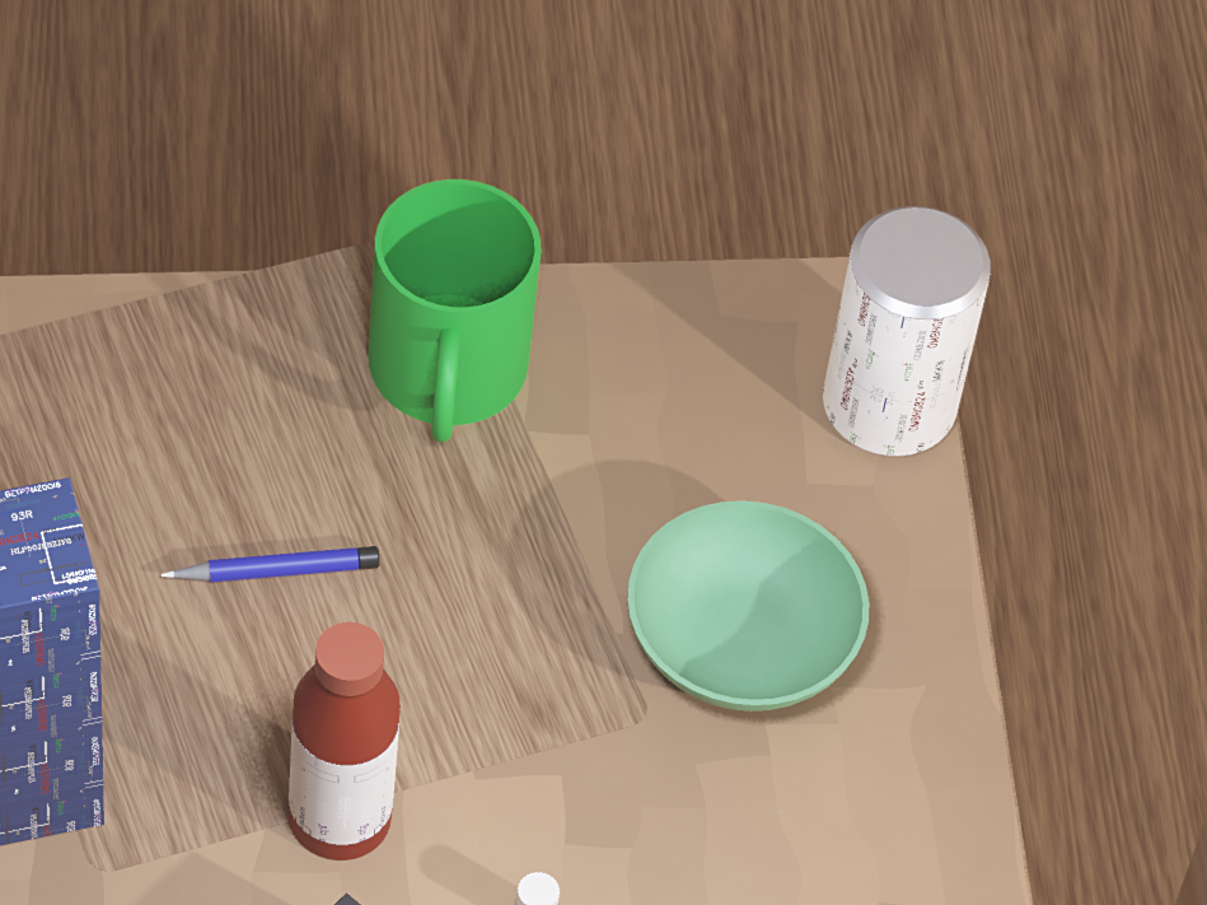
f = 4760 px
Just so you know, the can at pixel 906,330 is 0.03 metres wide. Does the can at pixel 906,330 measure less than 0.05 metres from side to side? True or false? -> True
